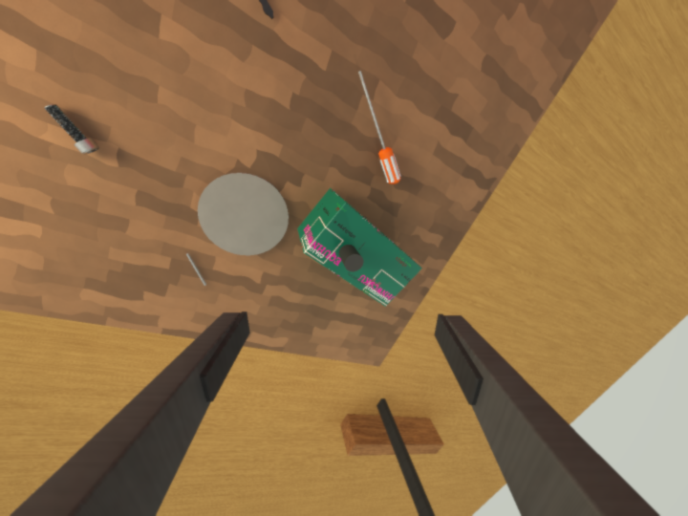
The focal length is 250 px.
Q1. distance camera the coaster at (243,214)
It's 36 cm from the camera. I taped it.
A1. 36 cm

